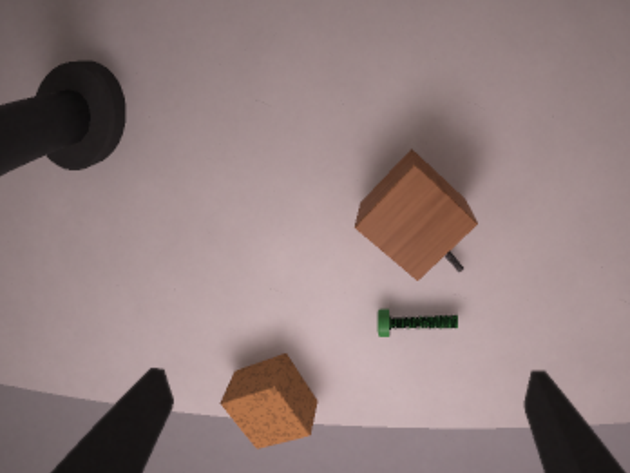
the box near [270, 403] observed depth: 361 mm.
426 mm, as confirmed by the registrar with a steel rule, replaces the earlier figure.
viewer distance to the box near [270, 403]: 426 mm.
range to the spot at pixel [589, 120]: 336 mm.
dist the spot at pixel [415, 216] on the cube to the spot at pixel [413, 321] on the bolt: 129 mm.
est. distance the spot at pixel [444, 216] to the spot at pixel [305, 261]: 152 mm.
